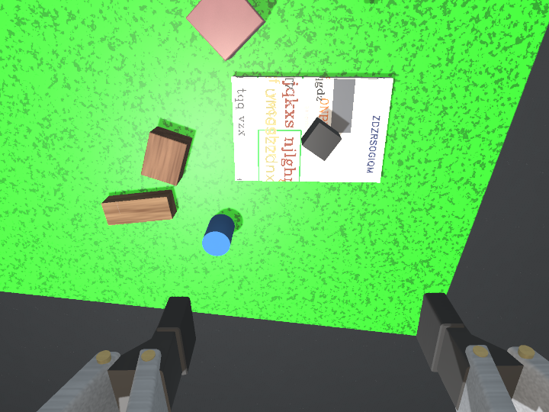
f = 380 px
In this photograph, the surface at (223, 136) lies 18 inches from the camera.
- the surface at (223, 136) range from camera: 18 inches
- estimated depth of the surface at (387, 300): 21.7 inches
